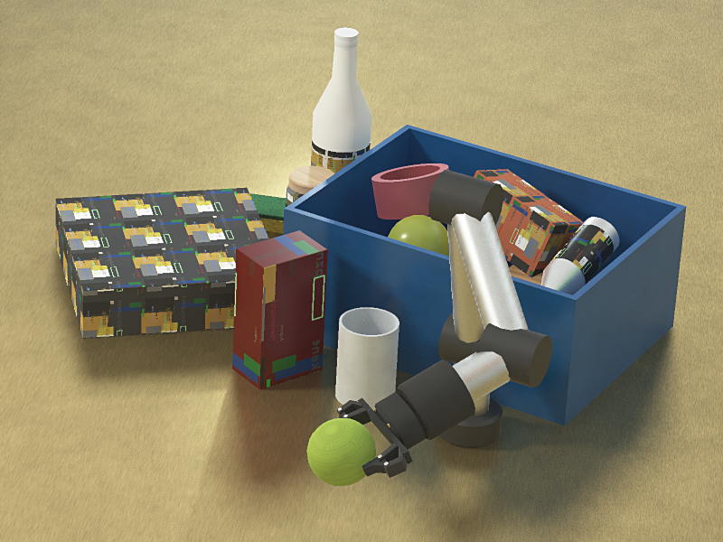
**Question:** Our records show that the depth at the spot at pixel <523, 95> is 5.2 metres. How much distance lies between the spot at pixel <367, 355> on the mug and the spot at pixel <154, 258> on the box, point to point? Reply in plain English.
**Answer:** The spot at pixel <367, 355> on the mug and the spot at pixel <154, 258> on the box are 0.42 metres apart.

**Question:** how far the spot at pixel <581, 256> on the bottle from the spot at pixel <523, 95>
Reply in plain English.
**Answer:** The 3D distance between the spot at pixel <581, 256> on the bottle and the spot at pixel <523, 95> comes to 0.98 metres.

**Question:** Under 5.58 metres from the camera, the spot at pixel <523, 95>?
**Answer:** Yep

